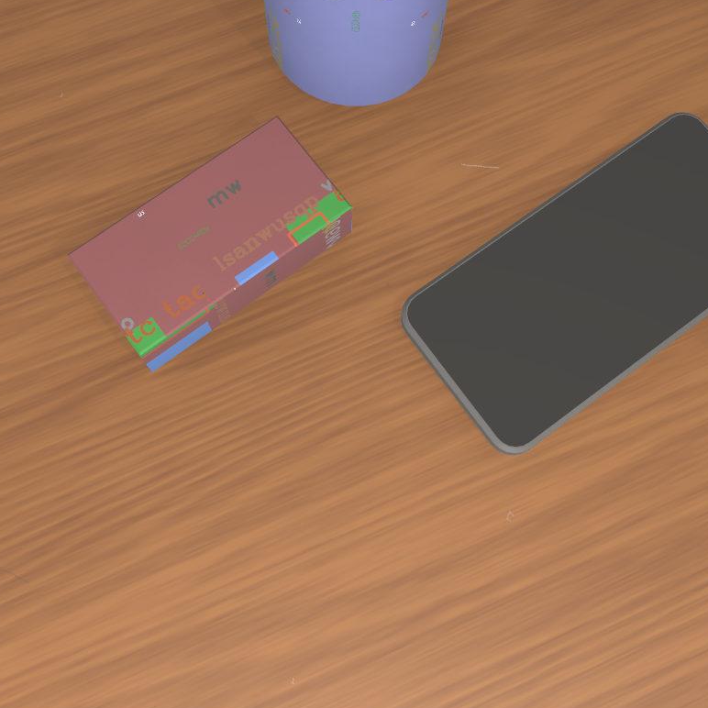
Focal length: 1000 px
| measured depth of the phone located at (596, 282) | 373mm. |
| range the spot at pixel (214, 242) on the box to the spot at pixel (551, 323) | 127mm. |
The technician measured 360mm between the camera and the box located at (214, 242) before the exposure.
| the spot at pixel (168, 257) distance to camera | 358mm. |
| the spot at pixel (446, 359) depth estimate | 368mm. |
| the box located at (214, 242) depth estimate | 360mm. |
